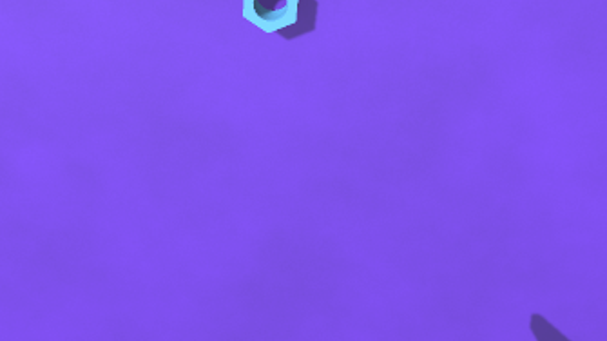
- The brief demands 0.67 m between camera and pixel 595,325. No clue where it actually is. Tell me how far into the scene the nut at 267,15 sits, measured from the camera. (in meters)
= 0.25
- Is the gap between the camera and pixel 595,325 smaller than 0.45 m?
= Yes.
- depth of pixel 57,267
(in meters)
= 0.31
